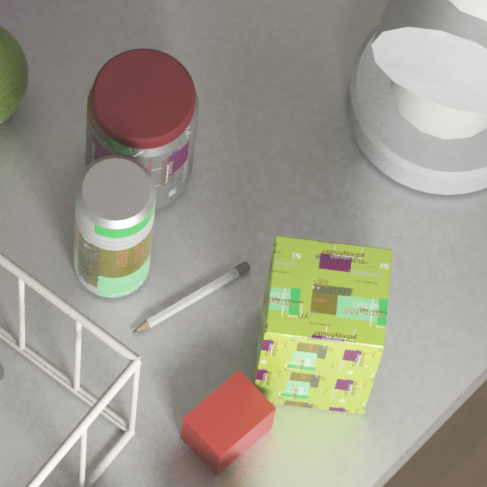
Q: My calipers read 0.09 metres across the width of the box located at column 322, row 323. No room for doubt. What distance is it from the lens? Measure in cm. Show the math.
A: Physical size ~ 9.0 cm (from the question)
Opposite edges: (260, 317), (384, 332)
Apparent size = sqrt((384 - 260)**2 + (332 - 317)**2) = 125 px
Focal length ~ 3050 px
Depth = focal length * physical size / apparent size = 3050 * 9.0 / 125 = 219.6 cm
